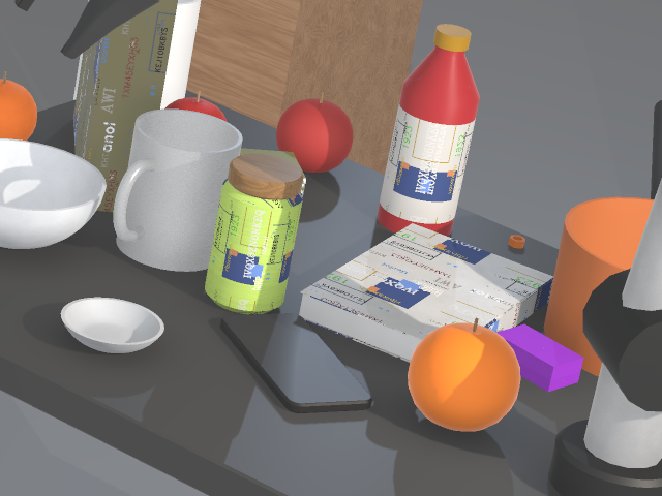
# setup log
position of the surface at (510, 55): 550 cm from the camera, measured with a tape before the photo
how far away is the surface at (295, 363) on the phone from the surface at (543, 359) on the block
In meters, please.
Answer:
0.2 metres
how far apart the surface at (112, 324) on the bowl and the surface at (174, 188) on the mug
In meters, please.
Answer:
0.14 metres
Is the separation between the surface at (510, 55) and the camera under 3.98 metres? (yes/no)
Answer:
no
